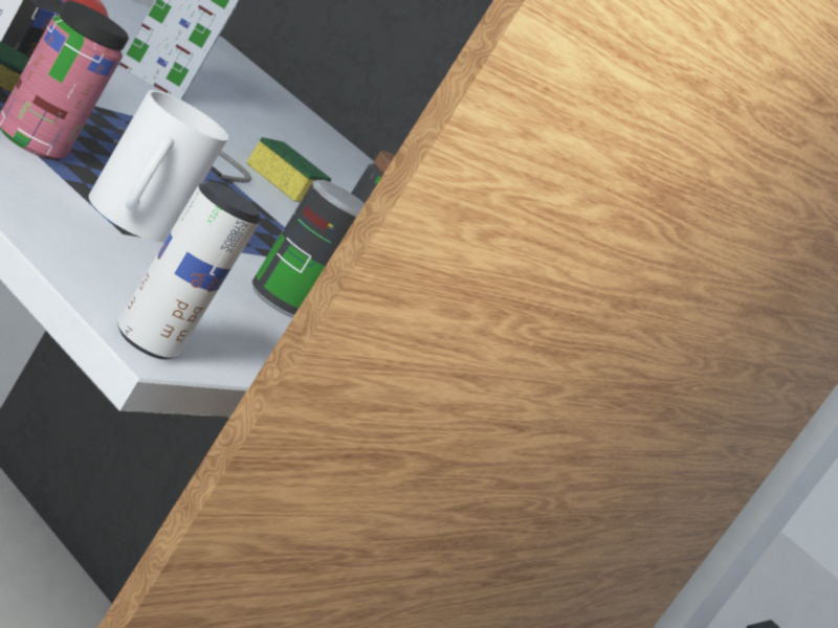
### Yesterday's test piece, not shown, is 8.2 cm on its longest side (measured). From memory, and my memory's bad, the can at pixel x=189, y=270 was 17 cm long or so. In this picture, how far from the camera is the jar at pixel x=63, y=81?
131.8 cm

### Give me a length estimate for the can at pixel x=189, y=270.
14 cm

